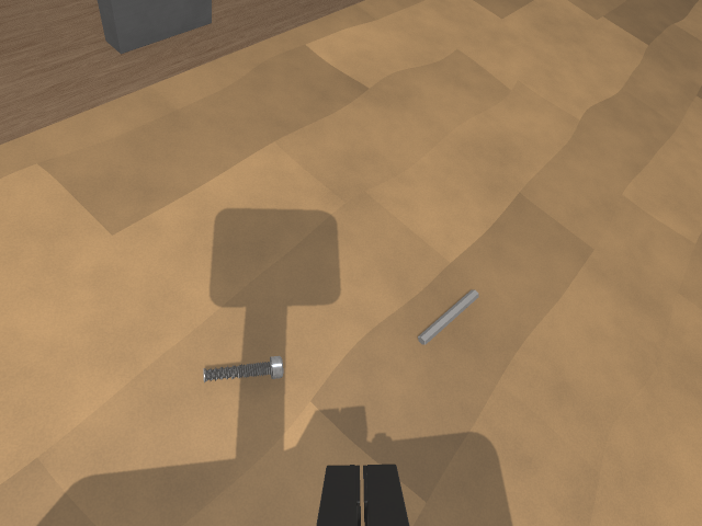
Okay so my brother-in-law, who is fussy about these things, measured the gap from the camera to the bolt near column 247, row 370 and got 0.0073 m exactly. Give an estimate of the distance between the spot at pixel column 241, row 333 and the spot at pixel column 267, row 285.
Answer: 0.027 m
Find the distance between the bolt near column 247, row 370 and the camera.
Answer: Roughly 0.193 m. The 0.0073 m figure must have the wrong number or unit.
